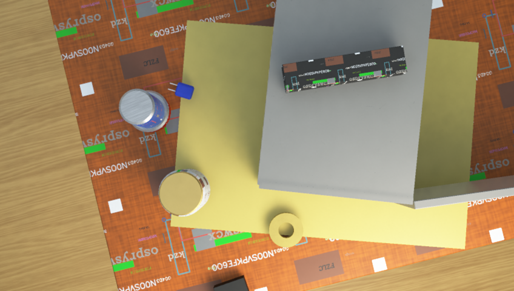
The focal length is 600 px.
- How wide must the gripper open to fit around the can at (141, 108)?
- Approx. 6.3 cm
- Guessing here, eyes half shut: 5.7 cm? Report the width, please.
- Approx. 6.3 cm
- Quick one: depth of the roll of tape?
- Approx. 121.4 cm
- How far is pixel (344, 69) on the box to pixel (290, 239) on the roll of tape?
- Approx. 40.8 cm
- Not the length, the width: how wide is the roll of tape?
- Approx. 6.8 cm
